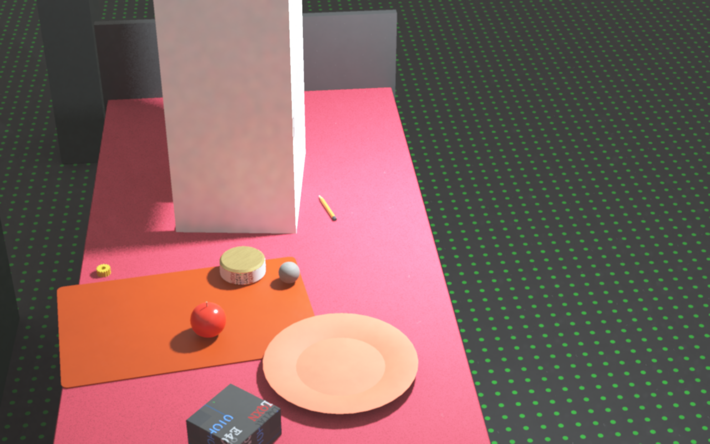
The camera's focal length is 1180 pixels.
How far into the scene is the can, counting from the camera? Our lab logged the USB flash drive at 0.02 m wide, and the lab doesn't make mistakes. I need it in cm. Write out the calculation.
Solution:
True size ≈ 8.3 cm
Opposite edges: (219, 265), (264, 265)
Size in the image = 264 - 219 = 45 px
Distance = focal length · true size / size in the image = 1180 · 8.3 / 45 = 217.6 cm
